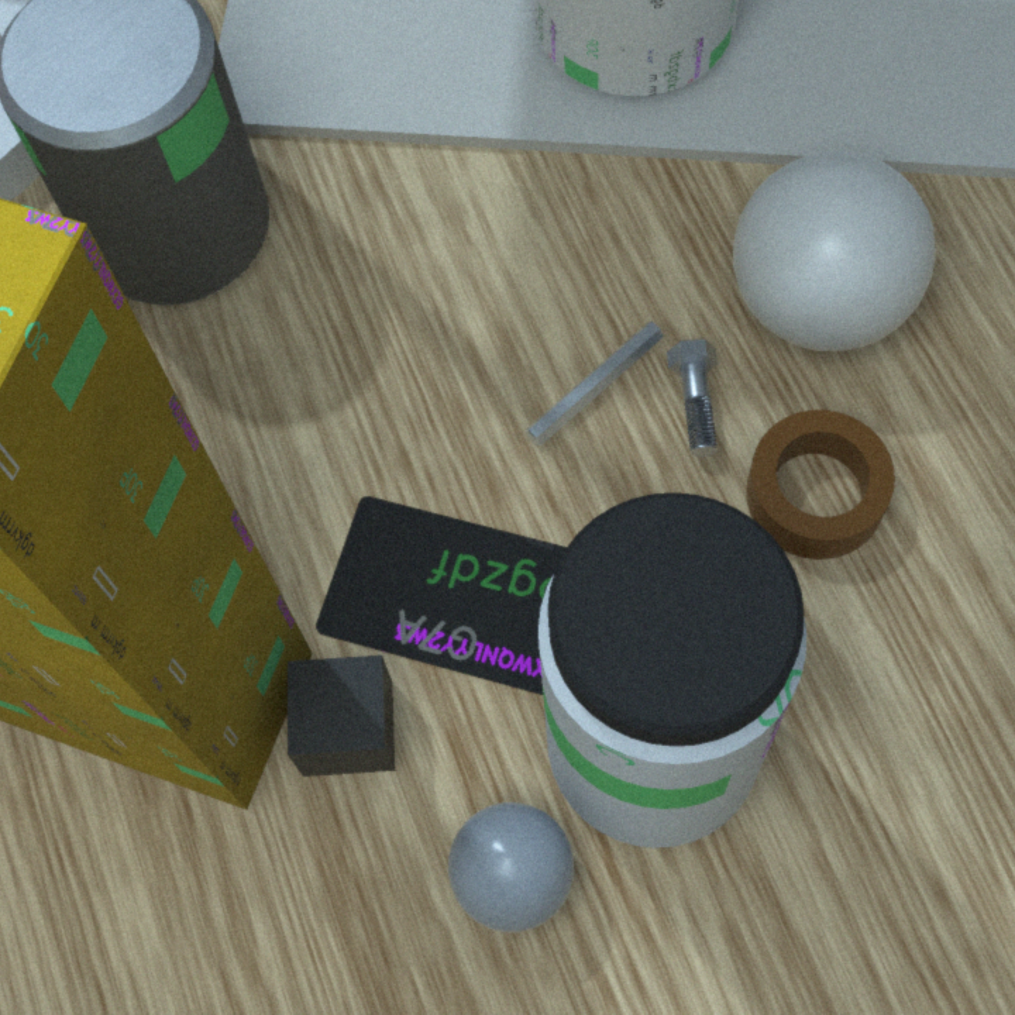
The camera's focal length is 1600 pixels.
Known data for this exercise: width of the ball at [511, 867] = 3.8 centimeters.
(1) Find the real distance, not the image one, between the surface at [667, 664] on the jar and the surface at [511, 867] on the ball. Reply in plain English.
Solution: Straight line: 11.7 centimeters.
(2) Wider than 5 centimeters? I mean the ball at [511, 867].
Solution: No
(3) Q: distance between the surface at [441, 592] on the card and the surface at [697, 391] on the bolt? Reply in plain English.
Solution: I get 11.6 centimeters.
